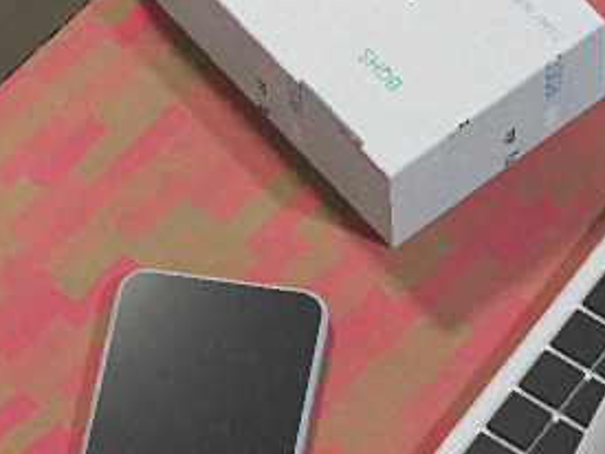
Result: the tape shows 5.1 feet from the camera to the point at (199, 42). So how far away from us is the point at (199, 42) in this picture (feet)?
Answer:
5.1 feet
